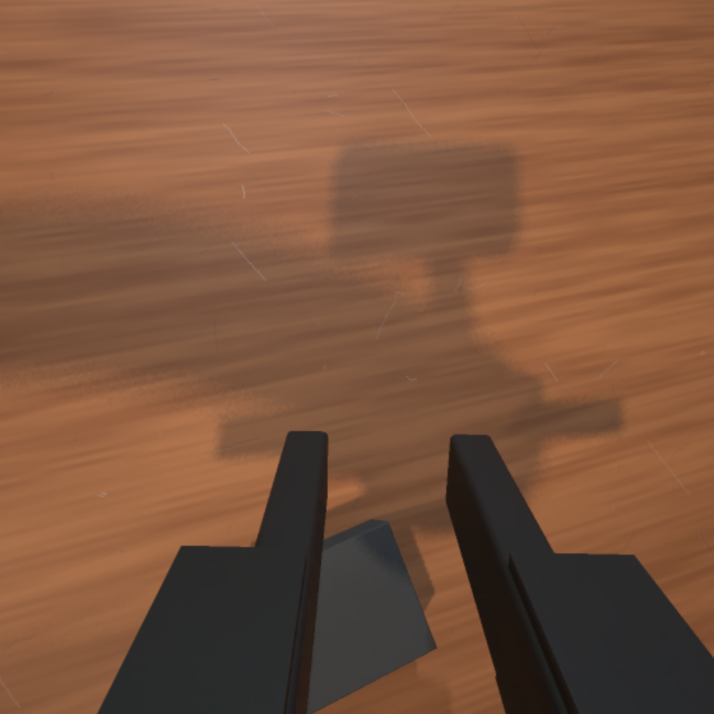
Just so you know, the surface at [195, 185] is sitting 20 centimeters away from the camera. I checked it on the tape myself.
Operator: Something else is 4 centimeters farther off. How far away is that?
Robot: 24 centimeters
